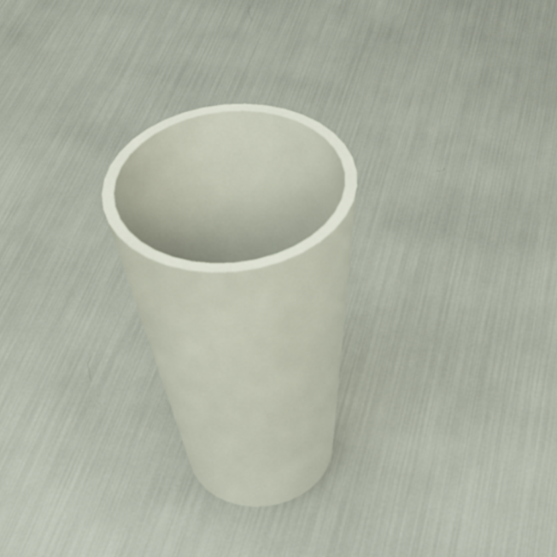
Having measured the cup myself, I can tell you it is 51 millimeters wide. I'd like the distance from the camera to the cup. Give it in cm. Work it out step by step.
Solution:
Physical size ≈ 5.1 cm (given)
Opposite edges: (147, 337), (349, 268)
Size in pixels = √((349 − 147)² + (337 − 268)²) = 213 px
Focal length ≈ 1310 px
Distance = focal length × physical size / size in pixels = 1310 × 5.1 / 213 = 31.4 cm
